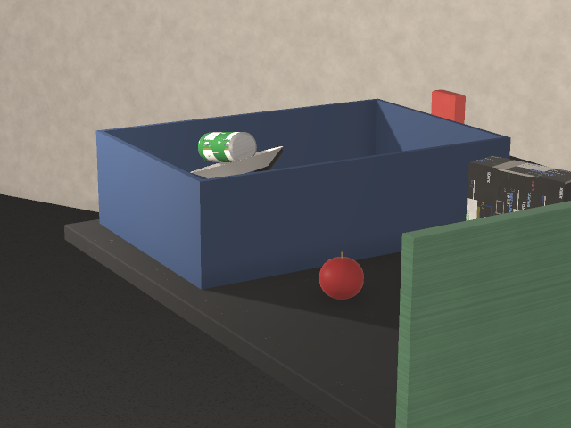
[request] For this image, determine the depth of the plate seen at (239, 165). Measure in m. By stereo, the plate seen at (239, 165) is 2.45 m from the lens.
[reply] Along the camera's viewing axis, the plate seen at (239, 165) is 2.45 m out.
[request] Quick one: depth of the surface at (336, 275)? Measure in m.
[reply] In camera coordinates, the surface at (336, 275) has a depth of 2.17 m.
